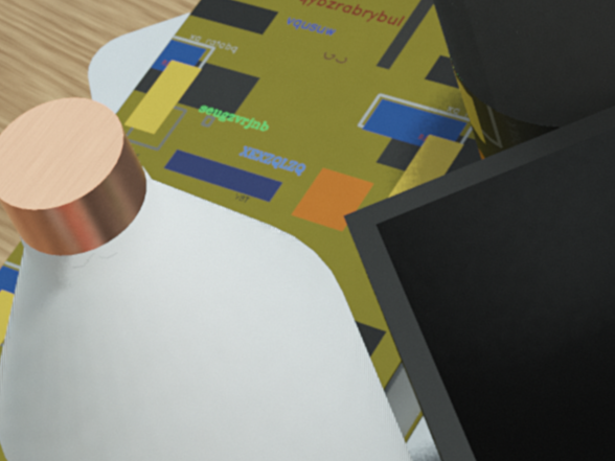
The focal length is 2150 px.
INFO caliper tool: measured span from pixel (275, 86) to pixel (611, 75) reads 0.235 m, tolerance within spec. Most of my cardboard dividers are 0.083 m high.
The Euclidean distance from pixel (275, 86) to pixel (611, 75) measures 0.235 m.
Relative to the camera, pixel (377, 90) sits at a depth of 0.774 m.
